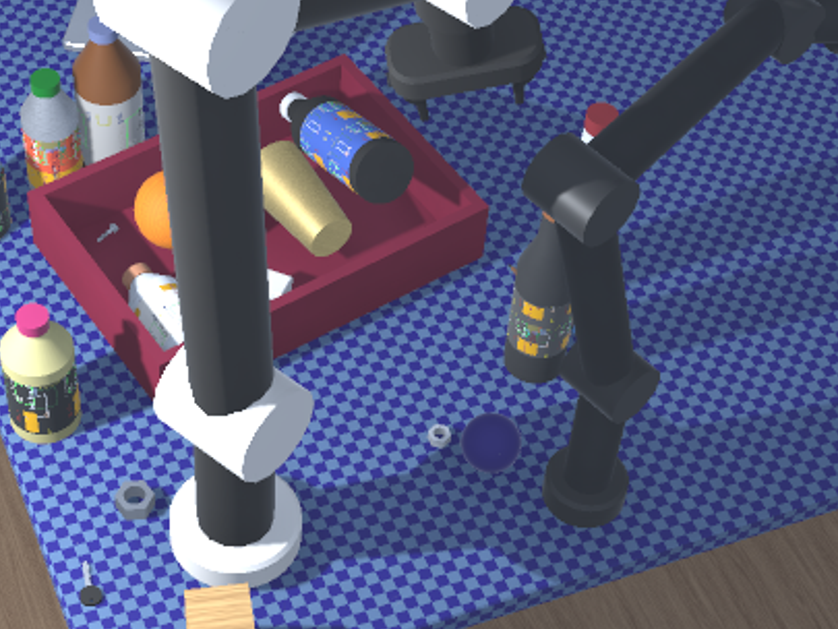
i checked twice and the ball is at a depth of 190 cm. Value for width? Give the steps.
Distance ~ 190.0 cm, as given
Edge pixels: (462, 442), (520, 442)
Apparent size = 520 - 462 = 58 px
Focal length ~ 2030 px
Physical size = distance * apparent size / focal length = 190.0 * 58 / 2030 = 5.4 cm
